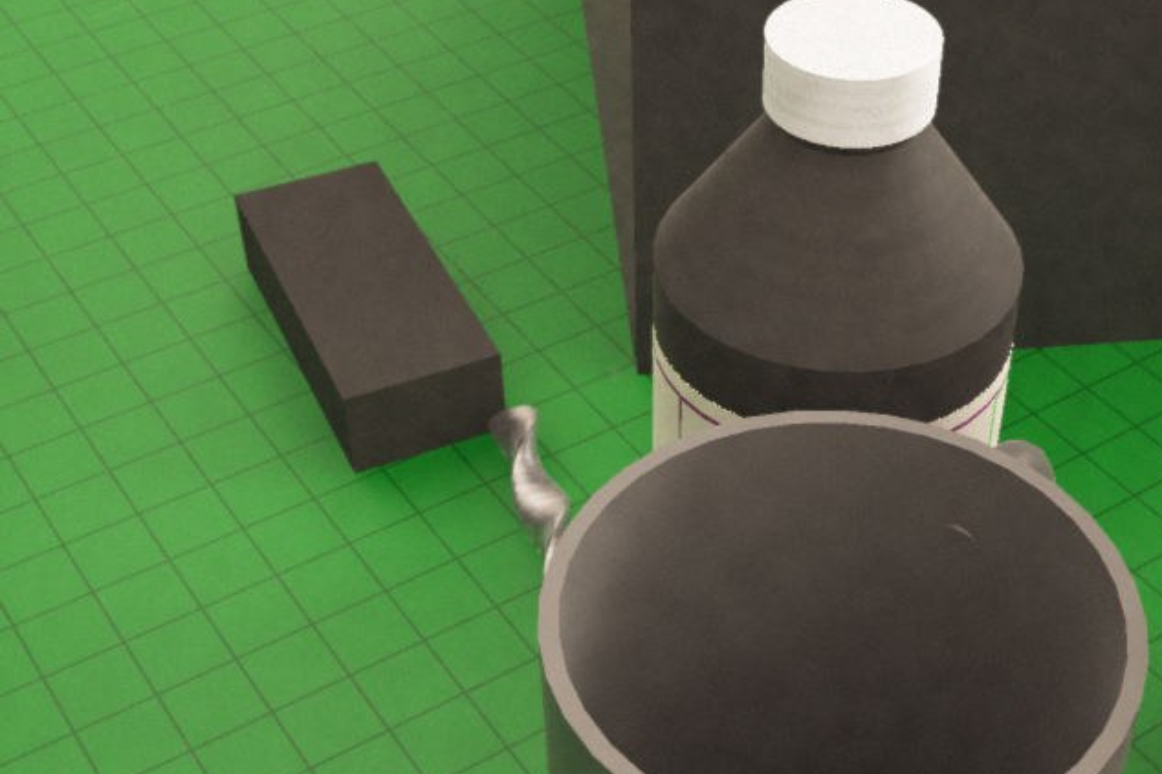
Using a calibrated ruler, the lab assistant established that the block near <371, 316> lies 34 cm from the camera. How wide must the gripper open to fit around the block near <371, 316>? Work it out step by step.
Depth ≈ 34.0 cm (as stated)
Edges: (292, 350), (447, 269)
Size in pixels = √((447 − 292)² + (350 − 269)²) = 175 px
Focal length ≈ 1870 px
True size = depth × size in pixels / focal length = 34.0 × 175 / 1870 = 3.2 cm
